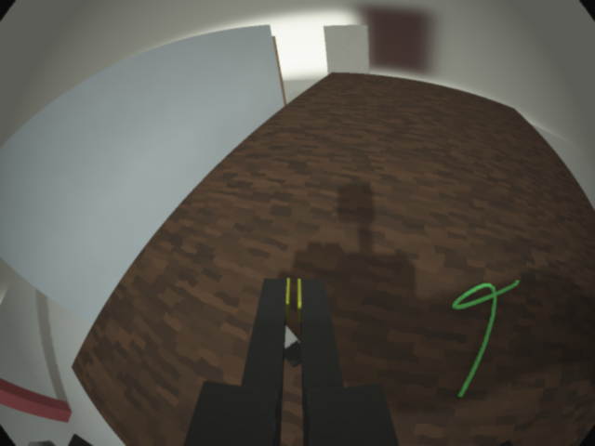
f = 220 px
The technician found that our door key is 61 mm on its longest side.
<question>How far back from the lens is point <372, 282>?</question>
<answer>I'd estimate 196 mm.</answer>
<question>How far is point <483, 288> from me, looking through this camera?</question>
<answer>Approximately 166 mm.</answer>
